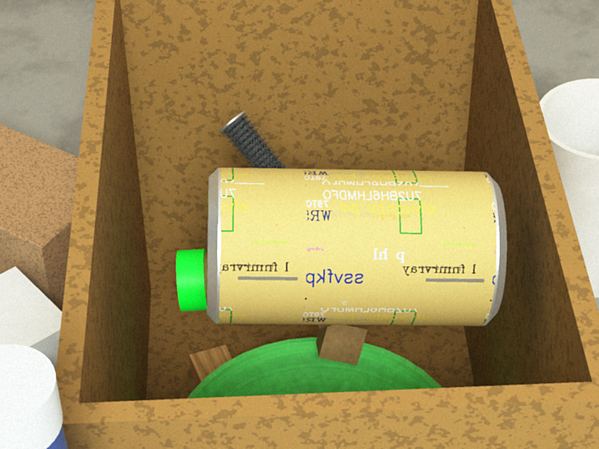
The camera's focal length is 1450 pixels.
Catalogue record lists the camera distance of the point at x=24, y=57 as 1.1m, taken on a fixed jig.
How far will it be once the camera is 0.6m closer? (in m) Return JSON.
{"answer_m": 0.5}
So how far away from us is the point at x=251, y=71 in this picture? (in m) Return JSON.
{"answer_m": 0.799}
